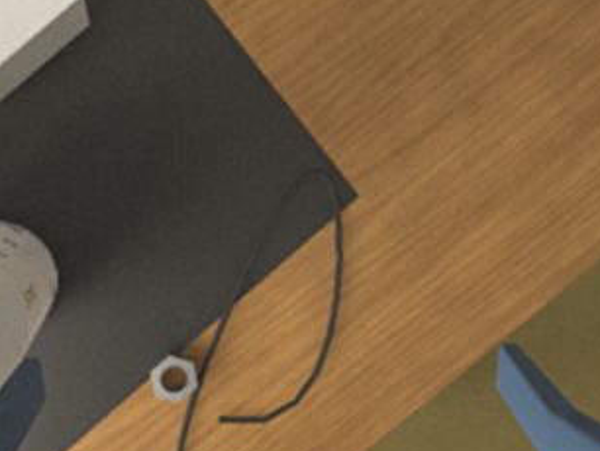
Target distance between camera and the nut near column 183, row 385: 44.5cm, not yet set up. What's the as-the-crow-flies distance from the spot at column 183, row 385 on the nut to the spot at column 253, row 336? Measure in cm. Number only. 5.3
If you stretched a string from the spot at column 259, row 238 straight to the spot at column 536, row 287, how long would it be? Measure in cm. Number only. 19.2
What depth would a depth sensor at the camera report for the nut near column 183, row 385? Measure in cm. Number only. 41.6
